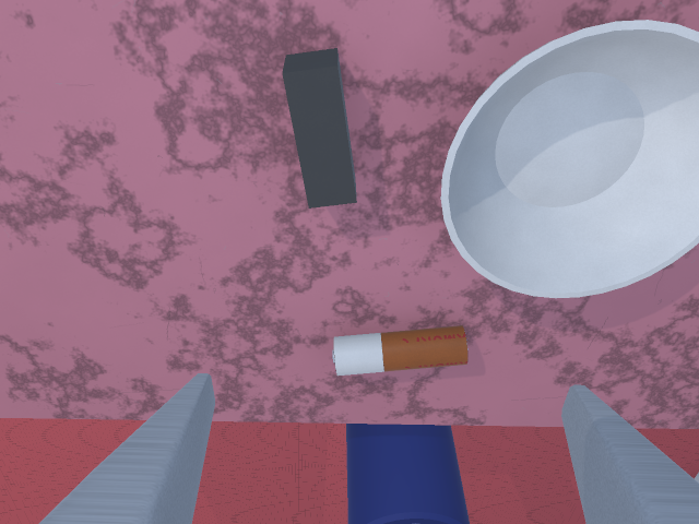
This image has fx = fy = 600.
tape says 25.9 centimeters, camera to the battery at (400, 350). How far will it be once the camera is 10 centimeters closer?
Going by the figure you gave, it's 15.9 centimeters.

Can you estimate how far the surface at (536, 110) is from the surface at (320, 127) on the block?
7.6 centimeters

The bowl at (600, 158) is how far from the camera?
21.9 centimeters.

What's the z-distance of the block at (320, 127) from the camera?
19.3 centimeters.

